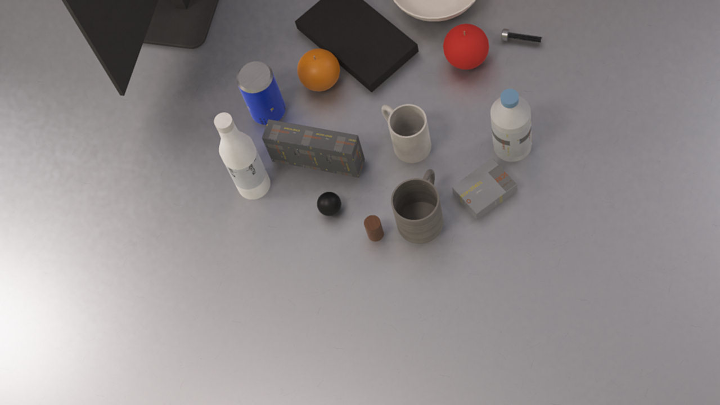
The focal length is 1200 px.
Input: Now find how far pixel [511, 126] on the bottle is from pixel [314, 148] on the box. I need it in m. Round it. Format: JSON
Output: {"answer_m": 0.3}
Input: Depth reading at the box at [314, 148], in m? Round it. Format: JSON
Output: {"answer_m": 2.1}
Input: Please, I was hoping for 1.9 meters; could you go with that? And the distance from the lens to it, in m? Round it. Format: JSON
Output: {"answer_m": 2.1}
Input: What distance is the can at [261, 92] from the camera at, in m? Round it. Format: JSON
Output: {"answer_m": 2.1}
